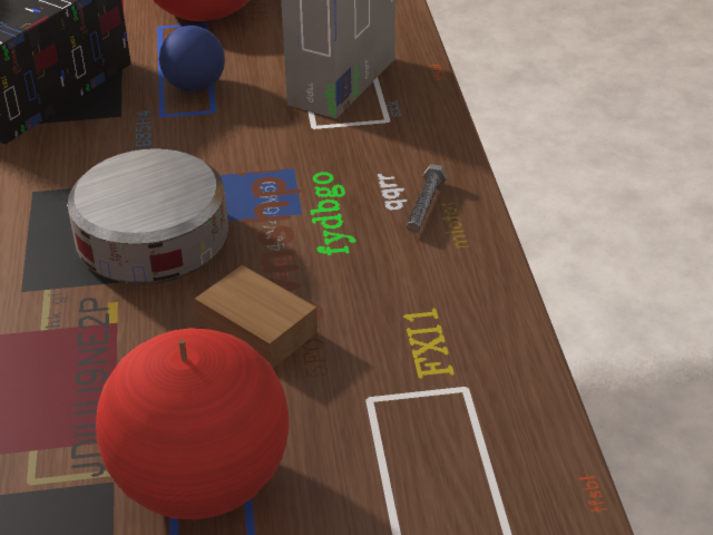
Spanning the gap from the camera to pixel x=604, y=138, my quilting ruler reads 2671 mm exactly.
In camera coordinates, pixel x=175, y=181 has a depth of 871 mm.
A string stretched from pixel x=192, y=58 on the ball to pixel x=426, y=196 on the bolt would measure 248 mm.
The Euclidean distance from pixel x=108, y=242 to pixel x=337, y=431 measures 215 mm.
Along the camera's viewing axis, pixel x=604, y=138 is 2671 mm out.
